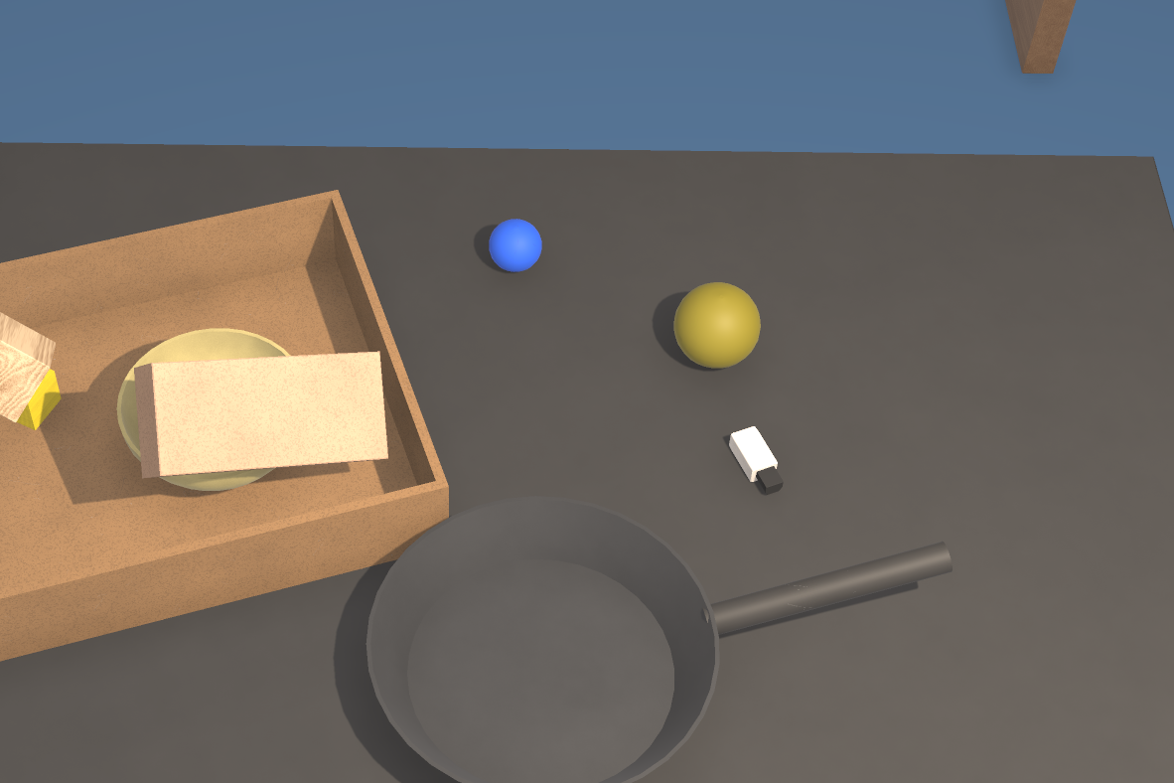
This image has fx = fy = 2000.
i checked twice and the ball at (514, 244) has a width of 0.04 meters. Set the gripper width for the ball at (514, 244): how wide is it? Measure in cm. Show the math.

True size = 4.0 cm (as stated)
So the width is 4.0 cm.
